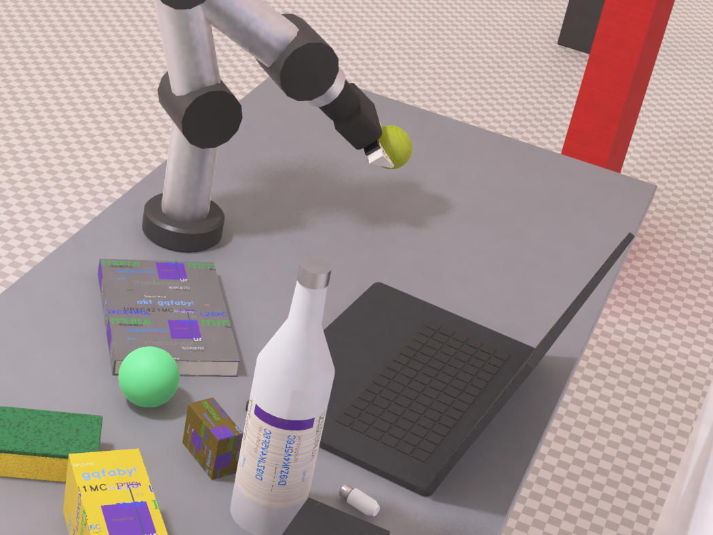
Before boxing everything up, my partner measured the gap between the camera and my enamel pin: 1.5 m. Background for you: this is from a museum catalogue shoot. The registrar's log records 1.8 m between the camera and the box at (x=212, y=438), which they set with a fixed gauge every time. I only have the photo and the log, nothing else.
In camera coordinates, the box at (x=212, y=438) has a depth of 1.8 m.
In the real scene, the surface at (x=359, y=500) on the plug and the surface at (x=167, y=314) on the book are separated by 0.44 m, point to point.
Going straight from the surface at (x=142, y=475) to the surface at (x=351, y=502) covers 0.29 m.
